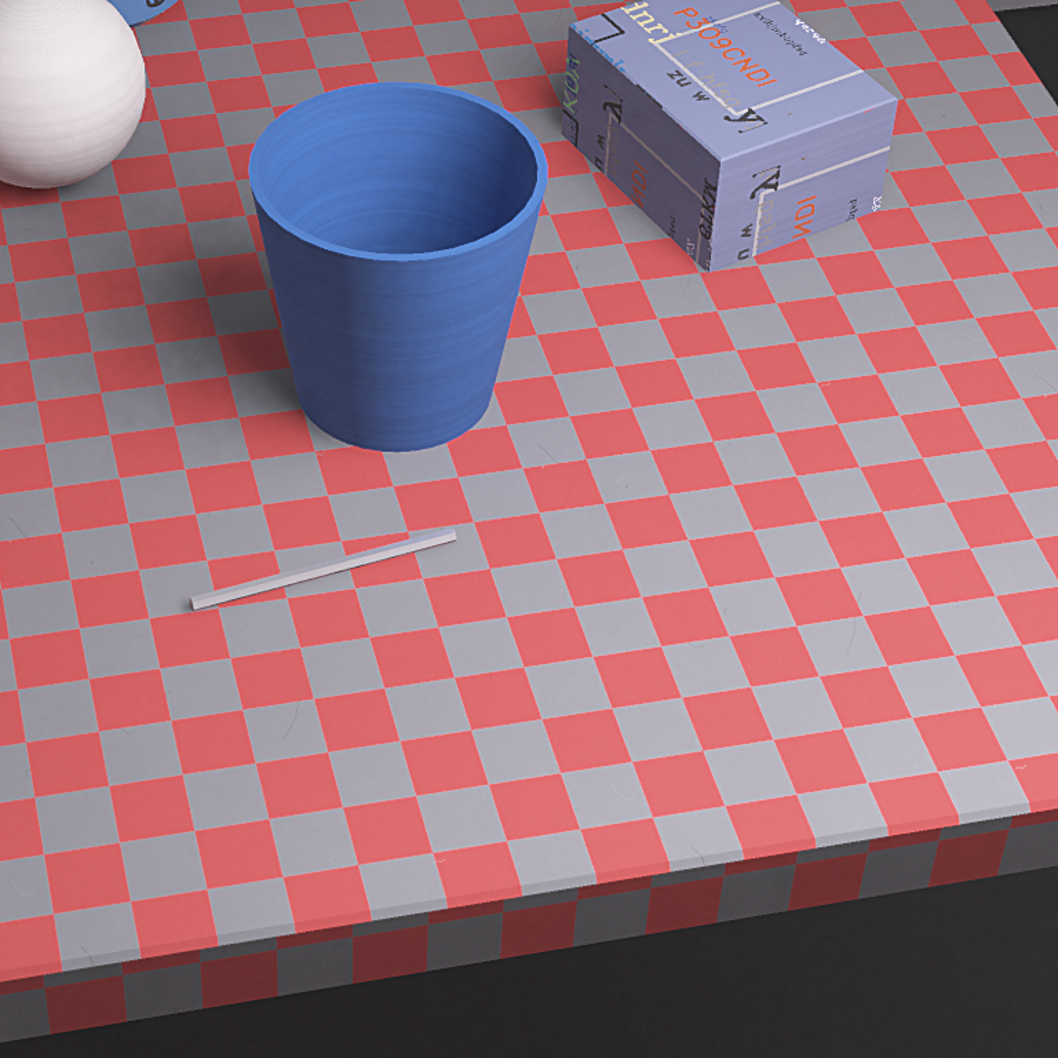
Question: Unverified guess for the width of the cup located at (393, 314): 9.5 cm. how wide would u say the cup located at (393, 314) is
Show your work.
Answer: Depth: about 80.5 cm
Edges: (261, 230), (517, 297)
Size in the image = sqrt((517 - 261)^2 + (297 - 230)^2) = 265 px
Focal length: about 2710 px
Actual size = depth * size in the image / focal length = 80.5 * 265 / 2710 = 7.9 cm
